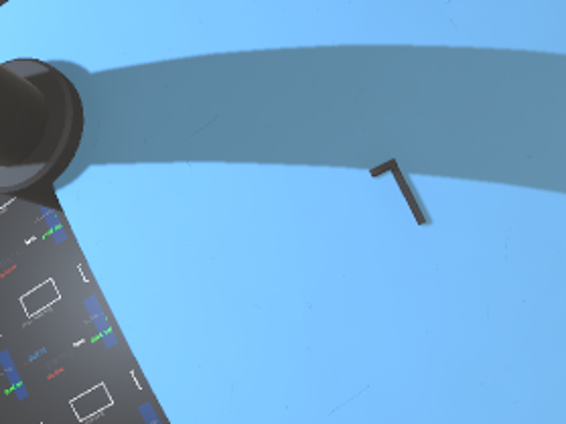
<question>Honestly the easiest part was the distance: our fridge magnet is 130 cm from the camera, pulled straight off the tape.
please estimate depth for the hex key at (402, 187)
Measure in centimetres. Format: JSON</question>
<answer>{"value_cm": 36}</answer>
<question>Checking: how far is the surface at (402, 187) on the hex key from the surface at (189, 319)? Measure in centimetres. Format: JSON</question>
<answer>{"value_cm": 14.6}</answer>
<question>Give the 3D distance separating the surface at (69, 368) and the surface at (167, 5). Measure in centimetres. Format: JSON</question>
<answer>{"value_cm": 78.7}</answer>
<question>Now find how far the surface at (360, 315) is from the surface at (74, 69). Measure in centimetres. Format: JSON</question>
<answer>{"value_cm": 24.3}</answer>
